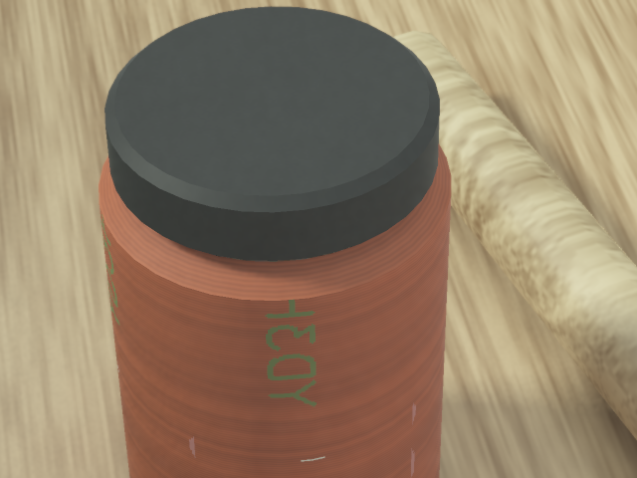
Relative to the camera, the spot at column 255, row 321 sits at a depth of 34.5 centimeters.
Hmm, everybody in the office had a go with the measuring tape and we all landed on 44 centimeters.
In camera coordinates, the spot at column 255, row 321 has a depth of 44 centimeters.
